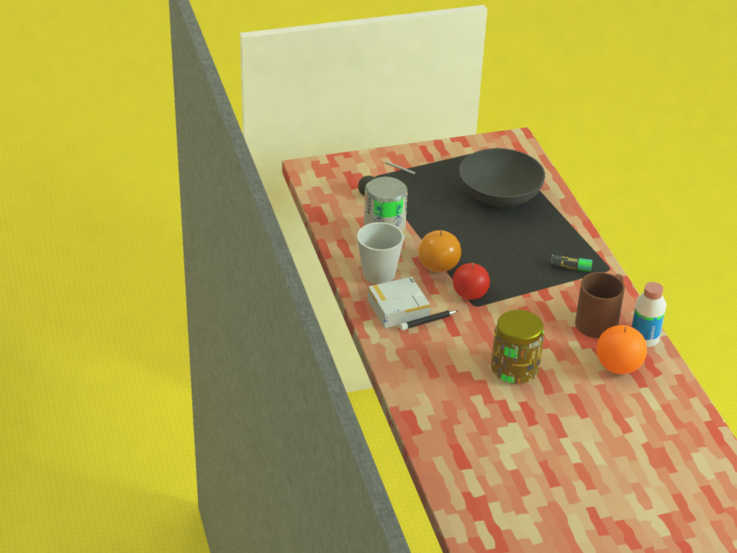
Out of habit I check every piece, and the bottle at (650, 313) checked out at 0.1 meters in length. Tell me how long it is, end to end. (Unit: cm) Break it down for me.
Physical span ≈ 10.0 cm, as given
No estimate is needed, so the answer is 10.0 cm.
